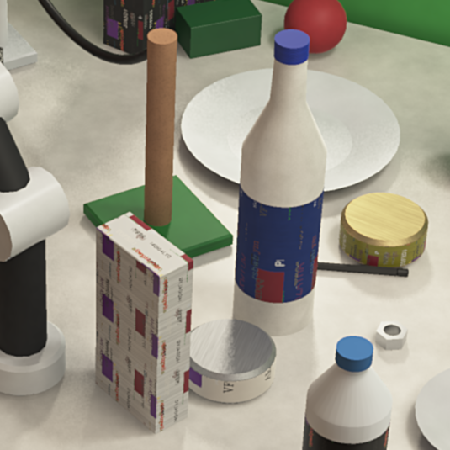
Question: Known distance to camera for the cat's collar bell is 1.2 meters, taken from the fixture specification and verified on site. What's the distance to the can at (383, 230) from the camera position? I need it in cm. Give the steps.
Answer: Physical size ≈ 8.4 cm
Endpoints: (339, 225), (427, 233)
Apparent size = √((427 − 339)² + (233 − 225)²) = 88 px
Focal length ≈ 2150 px
Depth = focal length × physical size / apparent size = 2150 × 8.4 / 88 = 205.2 cm
